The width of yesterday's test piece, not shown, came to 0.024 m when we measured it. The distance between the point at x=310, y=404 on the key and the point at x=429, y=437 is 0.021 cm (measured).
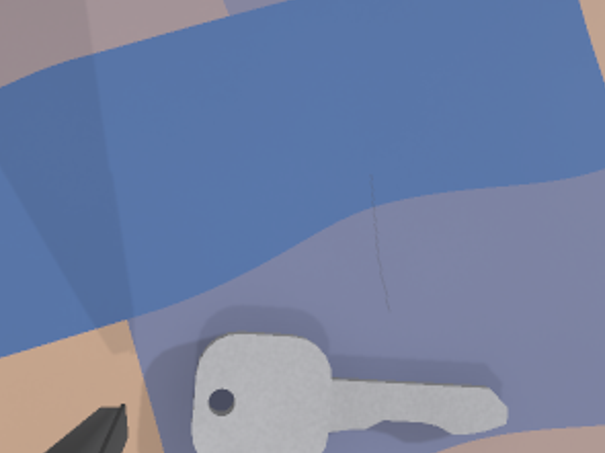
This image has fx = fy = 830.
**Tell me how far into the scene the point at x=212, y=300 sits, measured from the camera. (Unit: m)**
0.13 m

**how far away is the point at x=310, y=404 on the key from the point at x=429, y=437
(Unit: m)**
I think there's been a mix-up: it looks like 0.021 m, not 0.021 cm.

